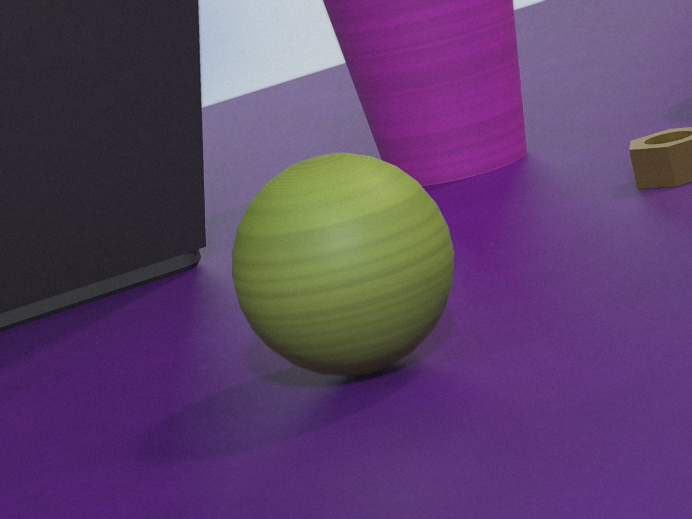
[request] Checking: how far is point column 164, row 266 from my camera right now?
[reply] Roughly 645 mm.
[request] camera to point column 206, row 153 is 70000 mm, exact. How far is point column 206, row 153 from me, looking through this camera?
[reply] It looks closer to 911 mm, so I'd double-check that 70000 mm.
